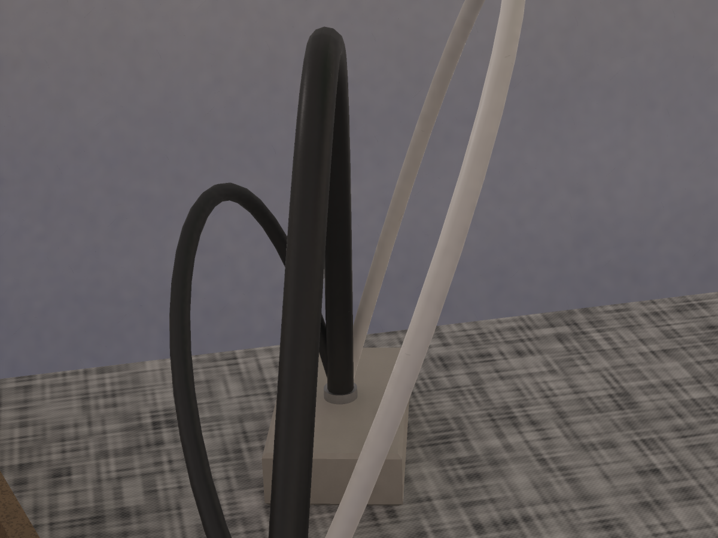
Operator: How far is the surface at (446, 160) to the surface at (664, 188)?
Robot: Roughly 192 millimeters.
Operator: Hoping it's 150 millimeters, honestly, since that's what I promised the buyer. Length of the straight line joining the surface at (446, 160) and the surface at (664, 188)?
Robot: Roughly 192 millimeters.
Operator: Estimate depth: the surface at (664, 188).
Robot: Roughly 1148 millimeters.
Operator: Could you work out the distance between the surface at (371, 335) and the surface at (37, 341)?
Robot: Roughly 358 millimeters.
